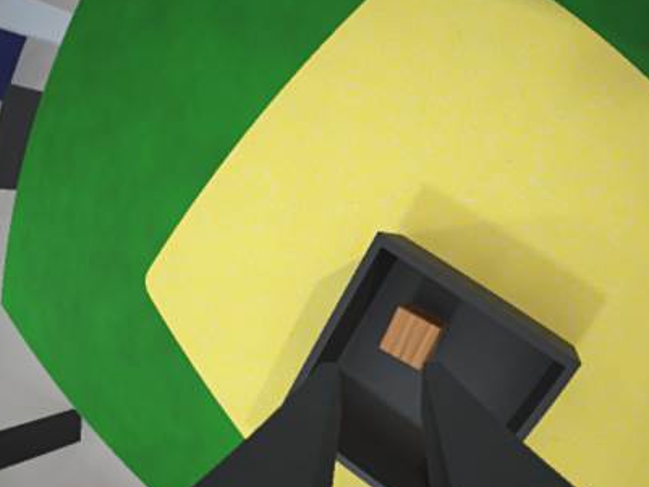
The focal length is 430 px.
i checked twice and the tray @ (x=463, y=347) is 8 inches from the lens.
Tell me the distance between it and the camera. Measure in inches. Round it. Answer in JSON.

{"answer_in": 8}

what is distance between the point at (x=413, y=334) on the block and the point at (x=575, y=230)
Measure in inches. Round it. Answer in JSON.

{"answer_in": 4}

